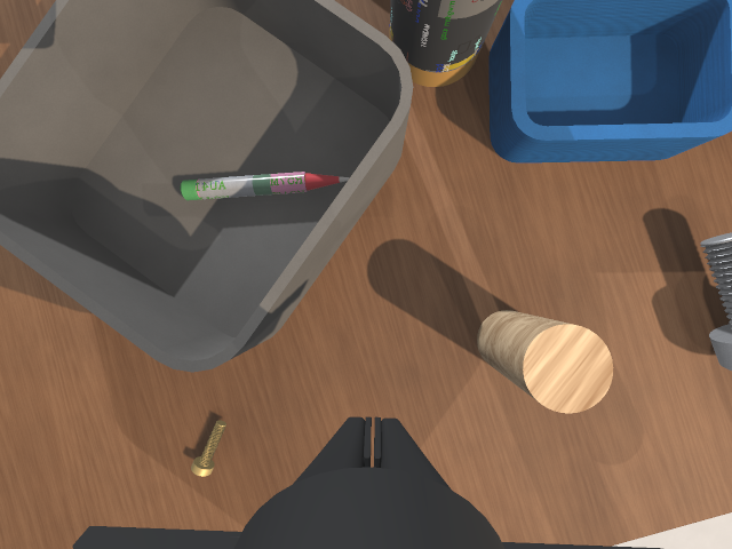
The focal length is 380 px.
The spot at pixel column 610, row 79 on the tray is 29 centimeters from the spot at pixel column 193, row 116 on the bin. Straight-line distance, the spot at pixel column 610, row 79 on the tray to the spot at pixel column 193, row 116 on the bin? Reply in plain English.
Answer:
It's 29 centimeters.
